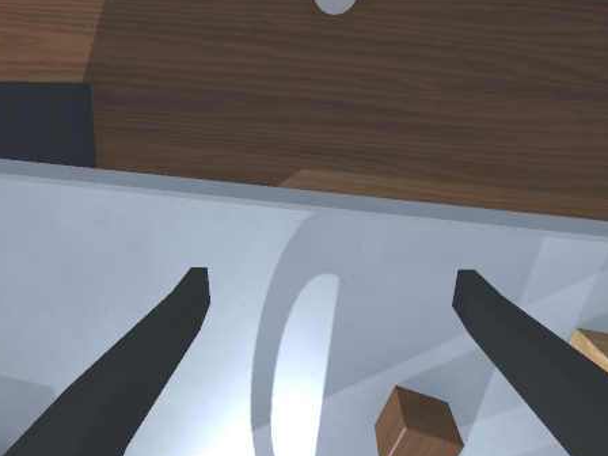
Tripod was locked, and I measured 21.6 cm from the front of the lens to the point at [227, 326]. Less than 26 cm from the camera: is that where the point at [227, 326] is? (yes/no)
Yes

